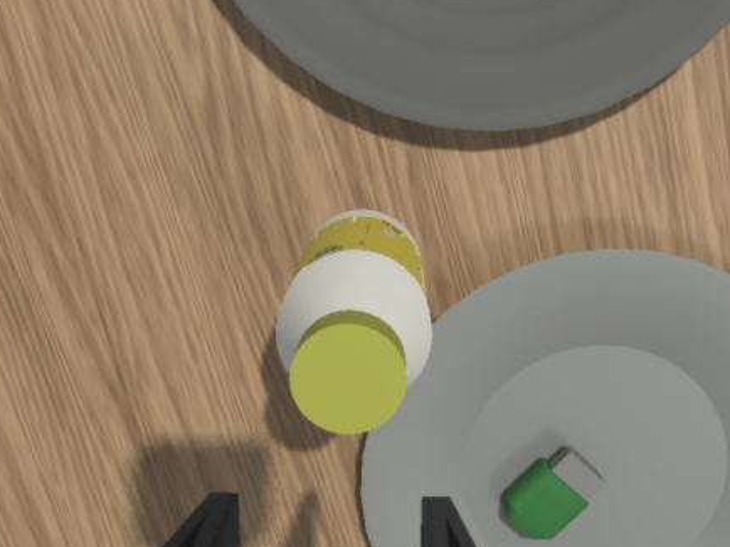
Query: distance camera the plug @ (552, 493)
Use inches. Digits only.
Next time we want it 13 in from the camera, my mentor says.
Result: 13.9
